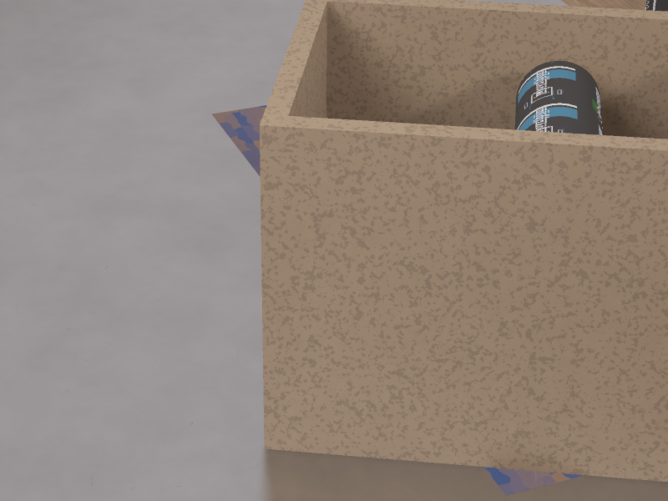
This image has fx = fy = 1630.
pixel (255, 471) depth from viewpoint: 983 millimeters
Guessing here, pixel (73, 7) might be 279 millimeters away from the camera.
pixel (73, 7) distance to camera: 1618 millimeters
